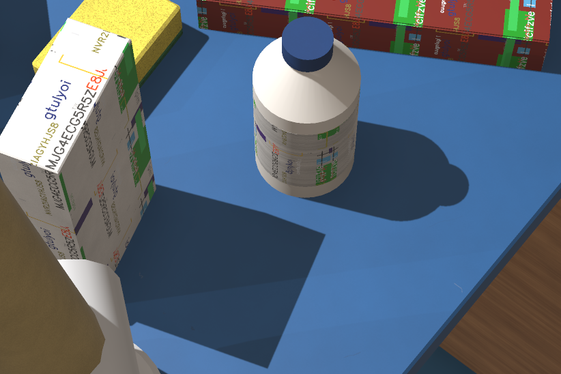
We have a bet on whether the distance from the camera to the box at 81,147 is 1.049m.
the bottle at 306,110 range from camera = 0.85m
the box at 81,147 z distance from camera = 0.768m
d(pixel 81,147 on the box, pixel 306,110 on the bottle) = 0.148m
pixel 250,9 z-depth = 0.97m
